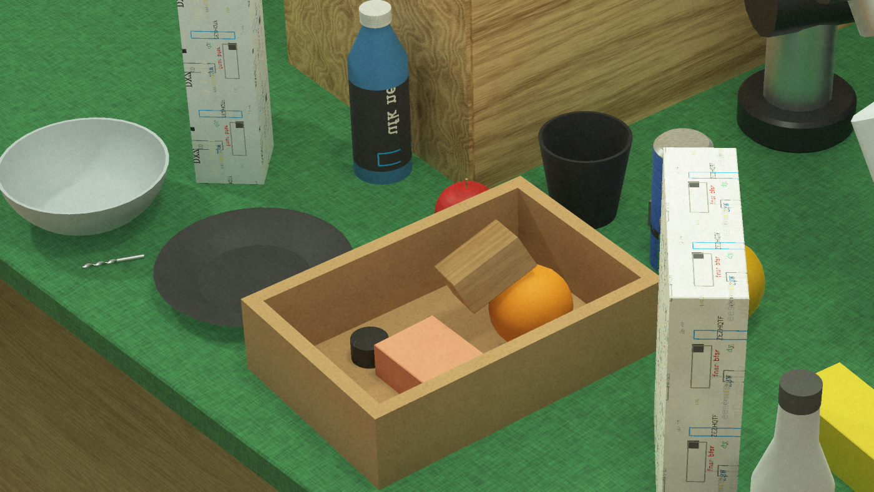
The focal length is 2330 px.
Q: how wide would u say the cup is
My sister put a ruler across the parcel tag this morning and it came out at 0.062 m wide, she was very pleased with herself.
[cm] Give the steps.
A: Distance ≈ 214.2 cm
Edge pixels: (542, 158), (624, 176)
Apparent span = √((624 − 542)² + (176 − 158)²) = 84 px
Real span = distance × apparent span ÷ focal length = 214.2 × 84 ÷ 2330 = 7.7 cm
